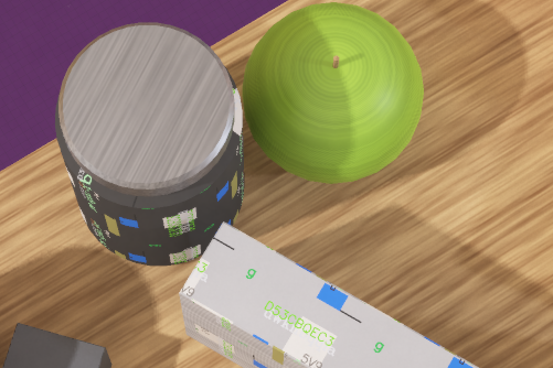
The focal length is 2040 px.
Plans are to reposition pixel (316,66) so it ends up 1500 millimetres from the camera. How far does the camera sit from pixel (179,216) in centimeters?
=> 87.2cm.
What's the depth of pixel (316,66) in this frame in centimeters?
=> 90.3cm.
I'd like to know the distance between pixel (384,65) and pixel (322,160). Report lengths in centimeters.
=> 5cm.
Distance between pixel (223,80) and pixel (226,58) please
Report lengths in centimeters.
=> 14cm.
